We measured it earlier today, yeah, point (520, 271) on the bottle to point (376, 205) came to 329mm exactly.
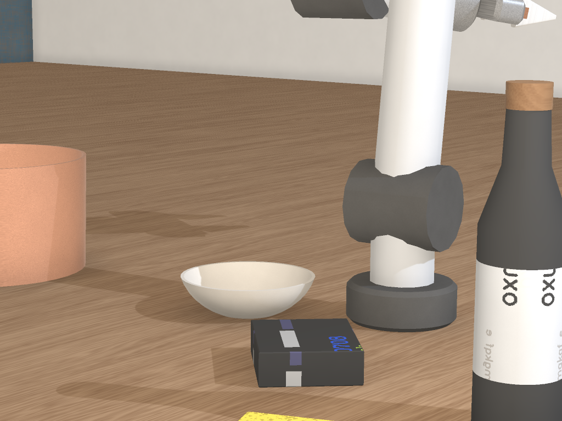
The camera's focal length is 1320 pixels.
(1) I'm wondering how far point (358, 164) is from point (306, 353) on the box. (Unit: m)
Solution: about 0.264 m
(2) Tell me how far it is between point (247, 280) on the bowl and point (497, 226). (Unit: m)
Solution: about 0.478 m
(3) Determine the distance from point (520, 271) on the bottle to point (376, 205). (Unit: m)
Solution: 0.329 m
